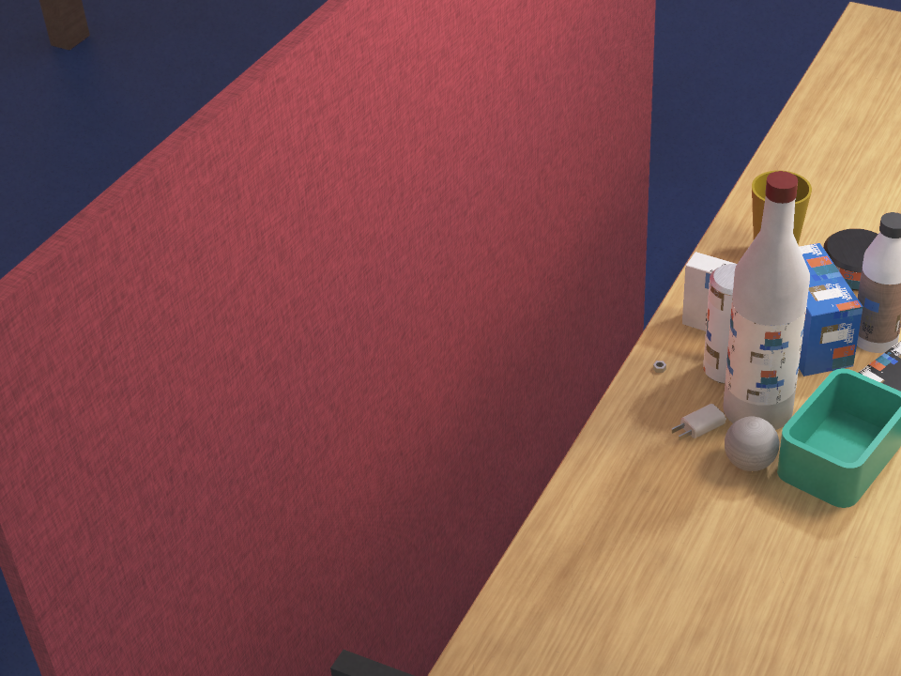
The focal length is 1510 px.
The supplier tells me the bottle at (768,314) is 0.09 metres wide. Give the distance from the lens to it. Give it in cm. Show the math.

Actual span ≈ 9.0 cm (your figure)
Endpoints: (733, 294), (806, 303)
Span in pixels = sqrt((806 - 733)^2 + (303 - 294)^2) = 74 px
Depth = focal length * actual span / span in pixels = 1510 * 9.0 / 74 = 183.6 cm
